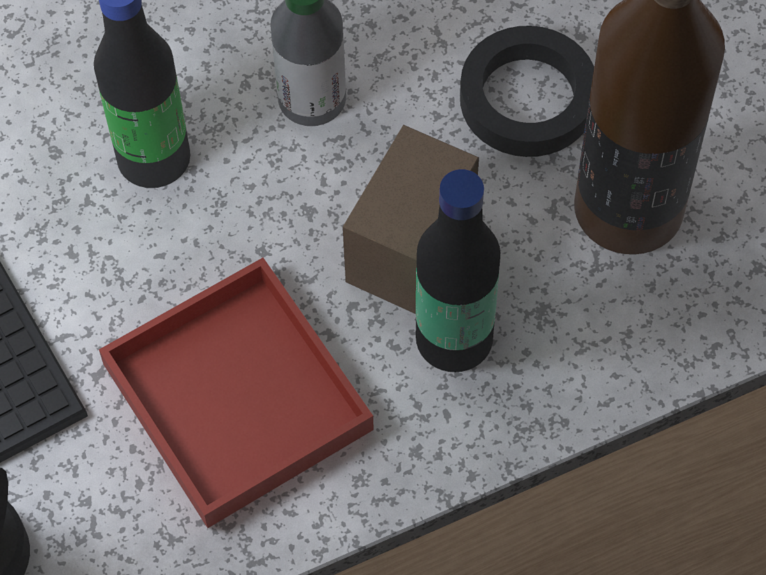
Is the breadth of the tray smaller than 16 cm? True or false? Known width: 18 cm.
False

